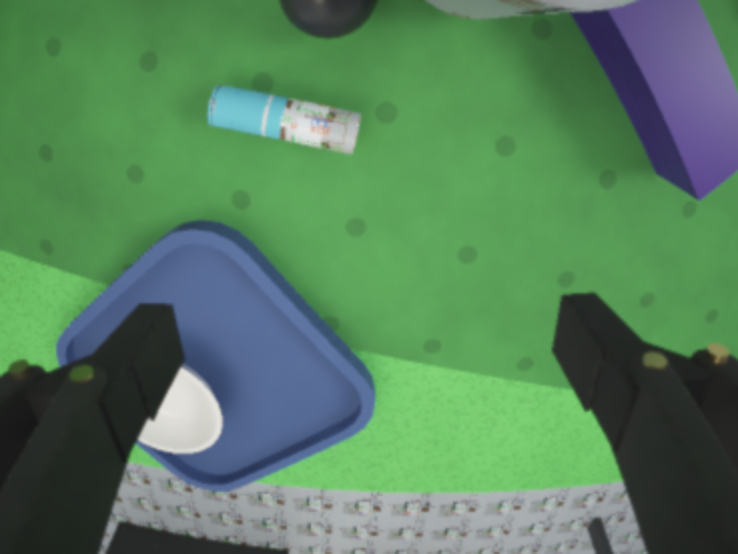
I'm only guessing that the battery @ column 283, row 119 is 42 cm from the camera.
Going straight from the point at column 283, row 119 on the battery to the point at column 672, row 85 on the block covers 16 cm.
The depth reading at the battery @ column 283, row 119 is 20 cm.
